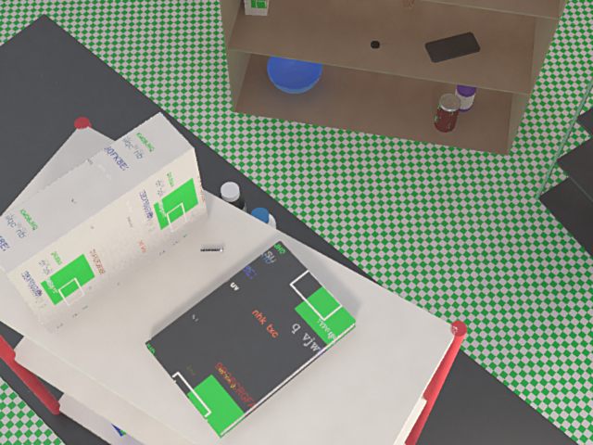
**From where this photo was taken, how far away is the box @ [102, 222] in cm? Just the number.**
82.7

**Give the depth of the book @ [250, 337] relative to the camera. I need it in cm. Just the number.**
89.4

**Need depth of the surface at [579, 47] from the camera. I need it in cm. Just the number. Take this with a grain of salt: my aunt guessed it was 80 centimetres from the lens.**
289.4

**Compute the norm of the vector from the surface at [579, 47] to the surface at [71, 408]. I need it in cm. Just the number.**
218

